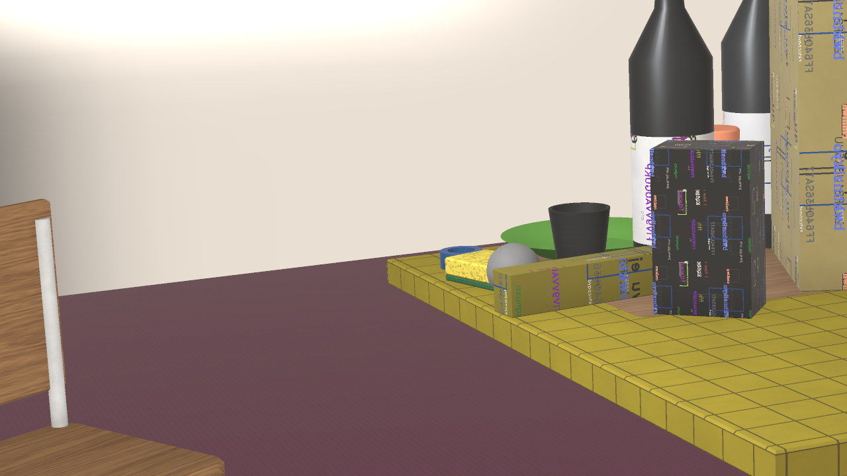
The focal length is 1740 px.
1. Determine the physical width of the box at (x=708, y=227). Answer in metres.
0.11 m
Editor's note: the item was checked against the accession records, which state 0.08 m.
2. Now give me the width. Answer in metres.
0.08 m
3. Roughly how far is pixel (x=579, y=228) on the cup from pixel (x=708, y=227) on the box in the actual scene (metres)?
0.16 m
